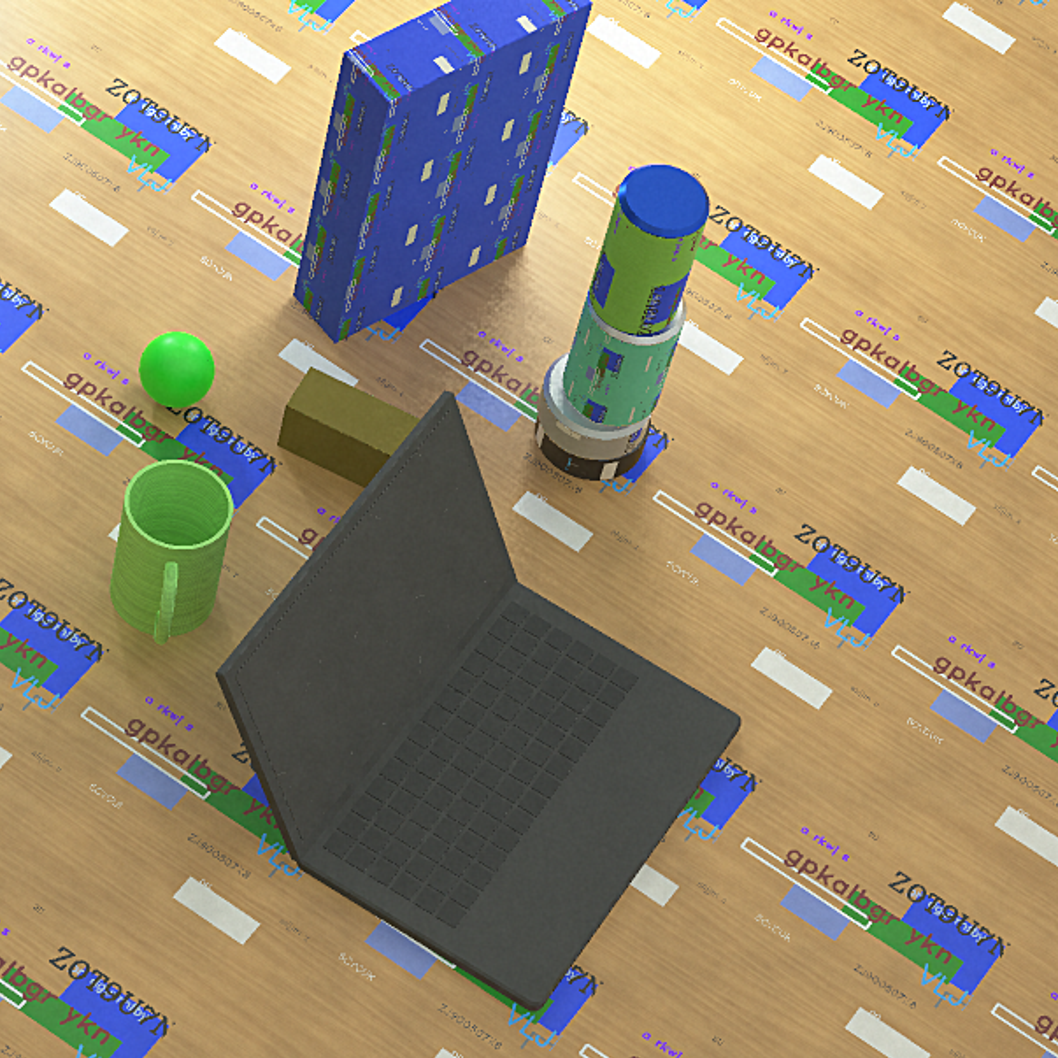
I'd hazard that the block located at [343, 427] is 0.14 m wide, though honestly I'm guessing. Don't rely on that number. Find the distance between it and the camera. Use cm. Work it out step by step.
Physical size ≈ 8.5 cm
Opposite edges: (289, 403), (391, 453)
Size in pixels = √((391 - 289)² + (453 - 403)²) = 114 px
Focal length ≈ 4390 px
Depth = focal length × physical size / size in pixels = 4390 × 8.5 / 114 = 327.3 cm
